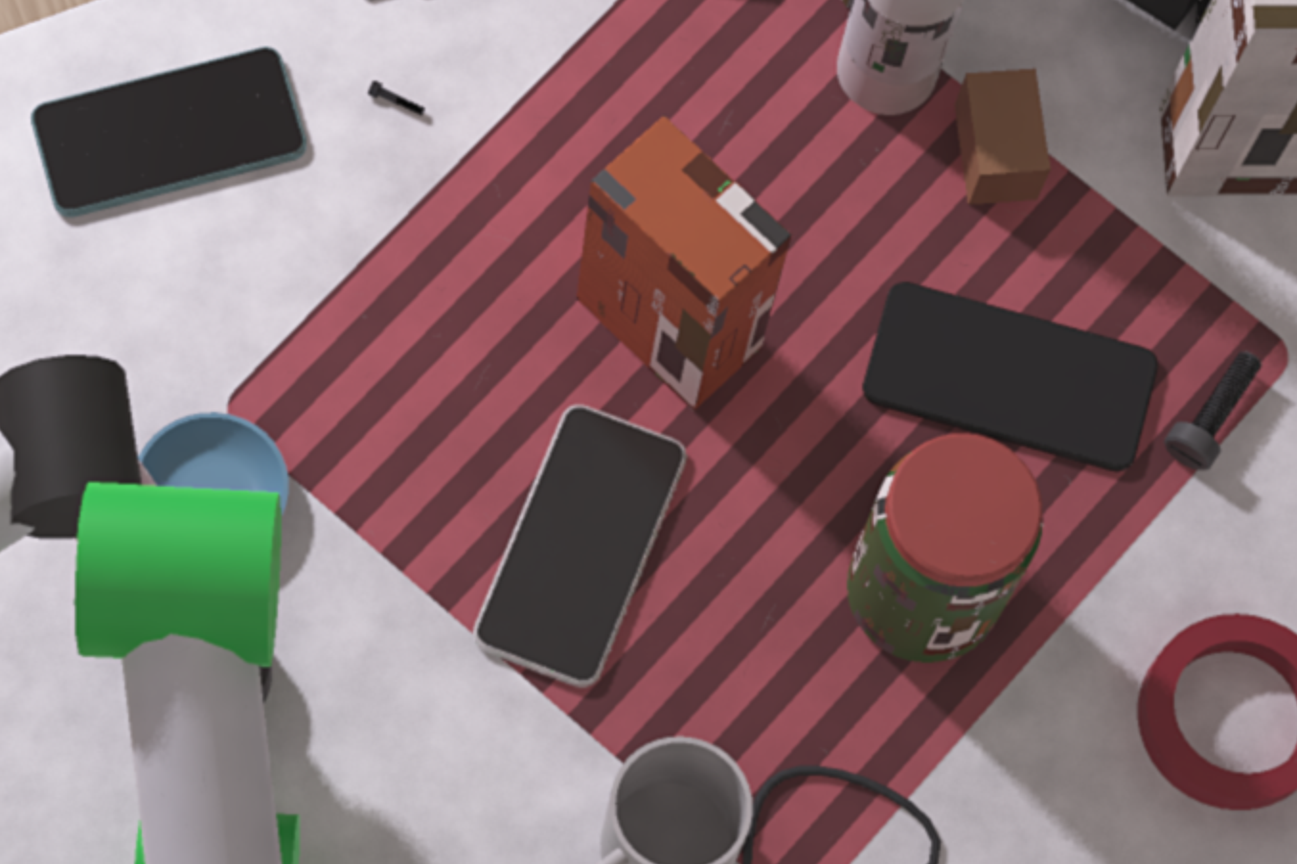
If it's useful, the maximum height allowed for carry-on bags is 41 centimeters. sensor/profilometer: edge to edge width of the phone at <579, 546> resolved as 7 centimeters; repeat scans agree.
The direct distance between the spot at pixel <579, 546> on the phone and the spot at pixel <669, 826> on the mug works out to 16 centimeters.
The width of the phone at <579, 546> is 7 centimeters.
